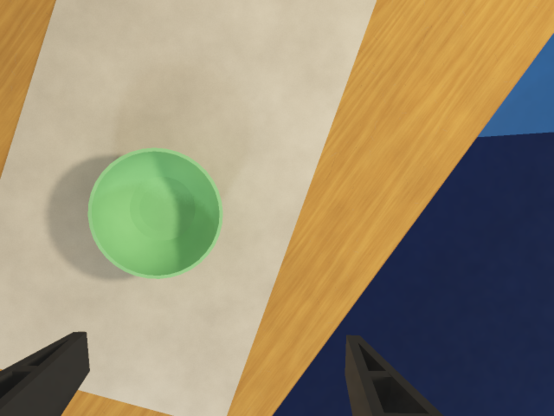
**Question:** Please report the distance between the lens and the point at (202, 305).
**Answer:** 46.8 centimeters

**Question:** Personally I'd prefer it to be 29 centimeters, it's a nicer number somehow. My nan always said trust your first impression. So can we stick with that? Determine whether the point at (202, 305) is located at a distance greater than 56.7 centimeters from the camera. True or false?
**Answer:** false

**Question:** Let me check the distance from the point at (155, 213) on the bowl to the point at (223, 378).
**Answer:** 18.2 centimeters

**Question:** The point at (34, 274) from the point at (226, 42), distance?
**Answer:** 28.5 centimeters

